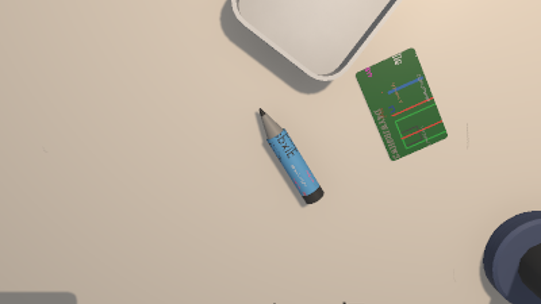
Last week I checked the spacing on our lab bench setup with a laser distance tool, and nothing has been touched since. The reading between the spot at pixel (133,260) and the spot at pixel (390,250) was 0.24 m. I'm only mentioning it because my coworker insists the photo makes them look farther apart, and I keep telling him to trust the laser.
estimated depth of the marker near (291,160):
0.353 m
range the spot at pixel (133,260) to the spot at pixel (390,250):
0.24 m
